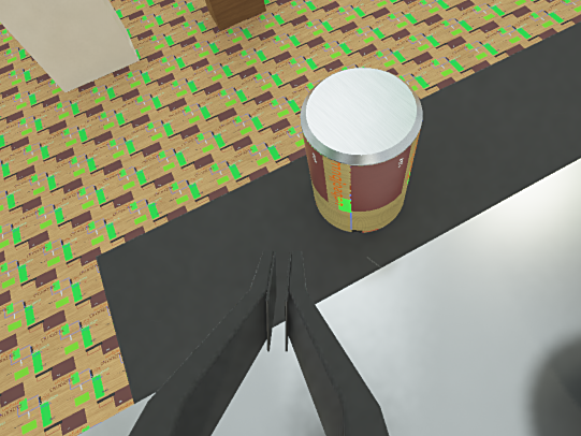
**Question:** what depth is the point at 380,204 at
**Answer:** That's 11.1 in.

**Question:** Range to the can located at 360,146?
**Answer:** The can located at 360,146 sits about 9.1 in away.

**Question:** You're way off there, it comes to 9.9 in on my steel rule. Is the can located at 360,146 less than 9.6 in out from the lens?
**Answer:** No

